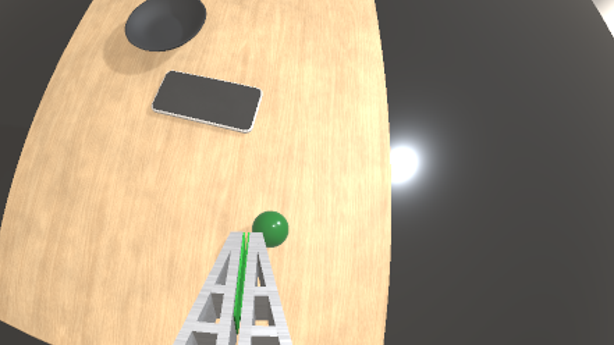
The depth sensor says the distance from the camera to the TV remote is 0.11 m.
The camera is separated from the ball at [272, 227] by 0.363 m.
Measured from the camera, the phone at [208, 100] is 0.443 m away.
